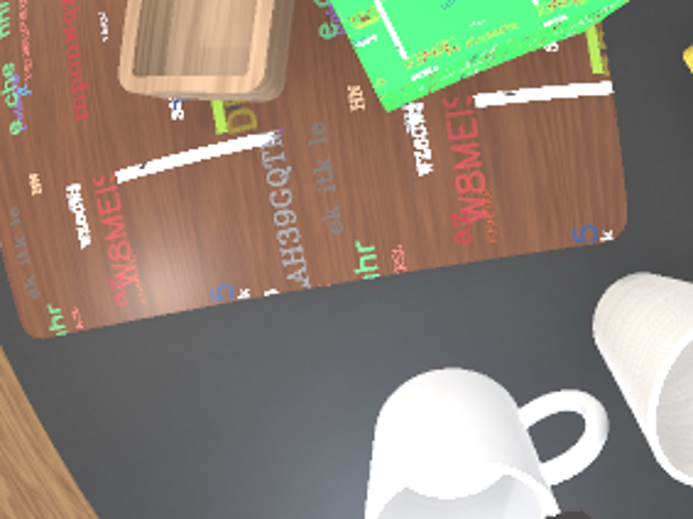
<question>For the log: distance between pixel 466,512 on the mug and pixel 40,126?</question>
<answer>12.6in</answer>
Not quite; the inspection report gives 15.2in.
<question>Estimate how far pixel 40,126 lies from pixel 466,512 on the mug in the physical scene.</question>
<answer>15.2in</answer>
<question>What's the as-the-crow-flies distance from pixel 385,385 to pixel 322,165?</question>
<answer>5.6in</answer>
